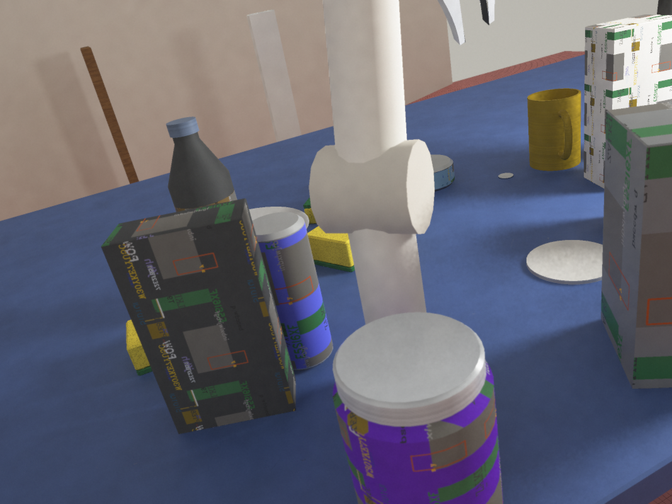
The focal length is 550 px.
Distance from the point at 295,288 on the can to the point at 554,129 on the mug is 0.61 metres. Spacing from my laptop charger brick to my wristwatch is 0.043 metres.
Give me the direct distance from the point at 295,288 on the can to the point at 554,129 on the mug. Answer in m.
0.61 metres.

